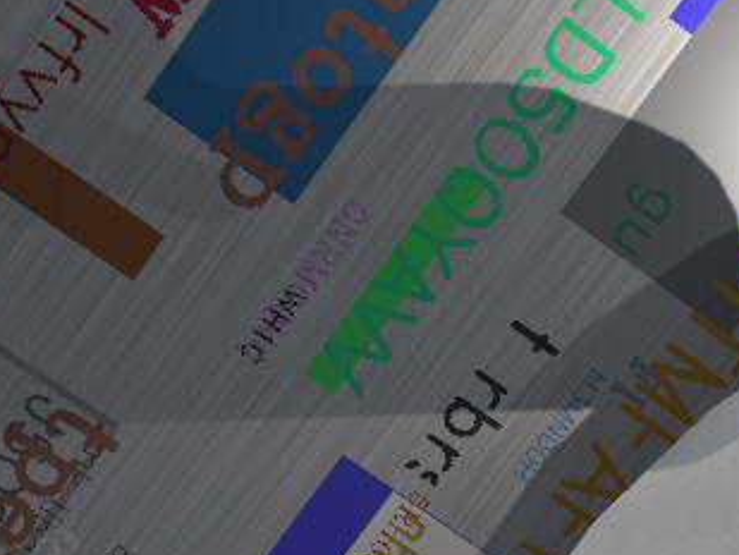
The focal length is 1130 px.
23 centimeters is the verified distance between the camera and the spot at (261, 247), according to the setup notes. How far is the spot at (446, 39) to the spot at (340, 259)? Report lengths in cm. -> I get 4.8 centimeters.
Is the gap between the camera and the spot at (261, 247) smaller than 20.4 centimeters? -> Nope
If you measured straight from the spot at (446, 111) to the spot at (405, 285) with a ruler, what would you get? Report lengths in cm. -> It comes to 3.6 centimeters.
